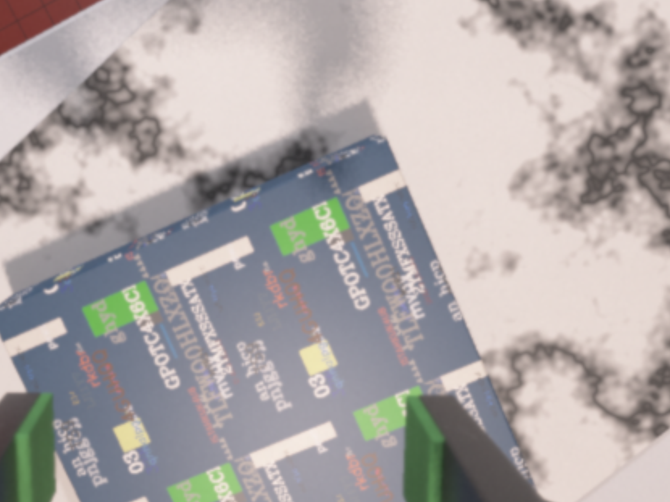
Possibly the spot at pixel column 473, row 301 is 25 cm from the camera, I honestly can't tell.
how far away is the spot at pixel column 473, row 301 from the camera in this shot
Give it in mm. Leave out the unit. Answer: 317
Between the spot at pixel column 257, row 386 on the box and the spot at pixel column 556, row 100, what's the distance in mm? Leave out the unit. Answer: 154
